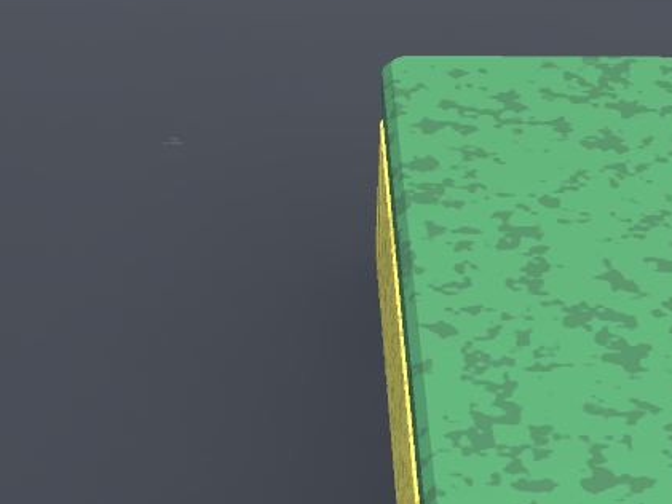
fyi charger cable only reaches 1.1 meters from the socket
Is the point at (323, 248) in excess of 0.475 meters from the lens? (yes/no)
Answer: No
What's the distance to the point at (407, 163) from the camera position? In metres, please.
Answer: Around 0.315 meters
